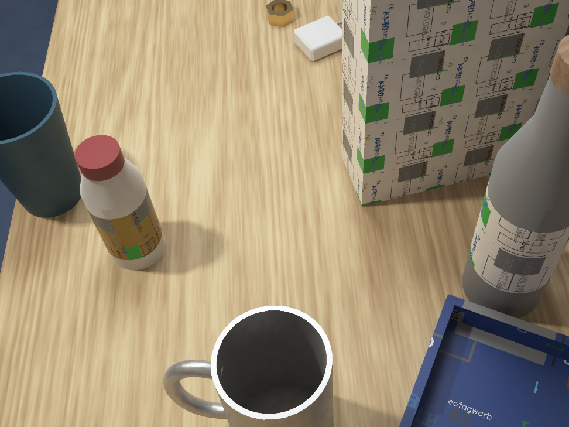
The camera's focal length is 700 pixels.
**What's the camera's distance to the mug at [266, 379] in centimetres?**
around 47.6 cm

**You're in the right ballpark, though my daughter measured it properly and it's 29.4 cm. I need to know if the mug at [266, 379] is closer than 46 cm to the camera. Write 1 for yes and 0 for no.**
1

